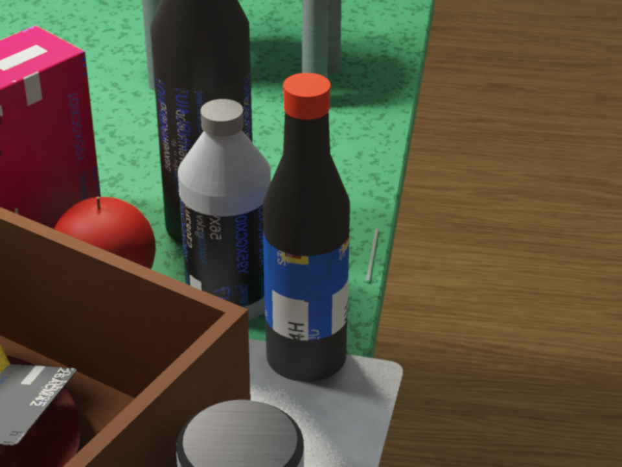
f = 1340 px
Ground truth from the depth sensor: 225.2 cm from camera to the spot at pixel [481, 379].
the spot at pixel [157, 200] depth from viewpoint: 116.1 cm
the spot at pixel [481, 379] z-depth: 225.2 cm
